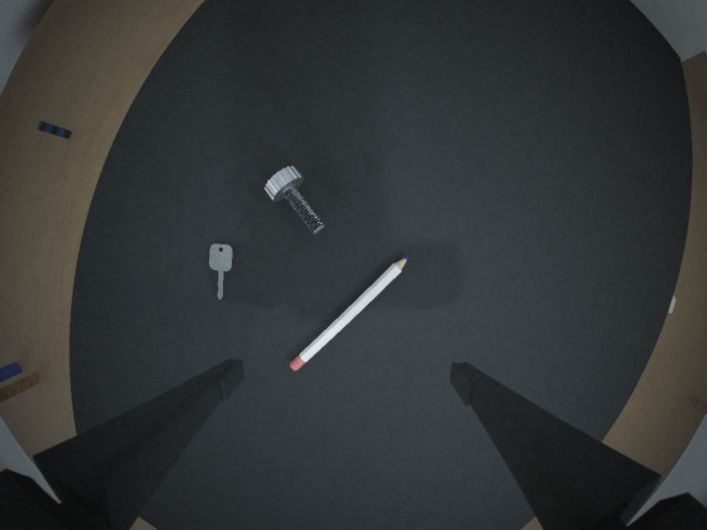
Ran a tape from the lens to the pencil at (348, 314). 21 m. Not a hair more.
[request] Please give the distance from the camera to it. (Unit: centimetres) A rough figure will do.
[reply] 21 m can't be right. It looks like about 21cm.
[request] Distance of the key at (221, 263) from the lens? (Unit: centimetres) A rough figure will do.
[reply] 22cm
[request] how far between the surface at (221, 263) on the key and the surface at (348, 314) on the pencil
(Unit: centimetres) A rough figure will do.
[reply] 11cm
